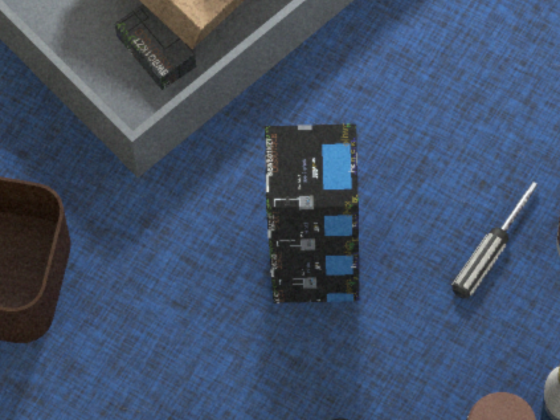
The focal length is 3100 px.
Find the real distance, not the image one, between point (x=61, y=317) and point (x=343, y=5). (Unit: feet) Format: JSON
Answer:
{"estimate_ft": 1.3}
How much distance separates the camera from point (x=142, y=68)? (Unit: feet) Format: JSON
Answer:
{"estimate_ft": 9.3}
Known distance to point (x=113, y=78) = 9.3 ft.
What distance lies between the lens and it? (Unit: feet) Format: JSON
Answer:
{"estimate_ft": 9.3}
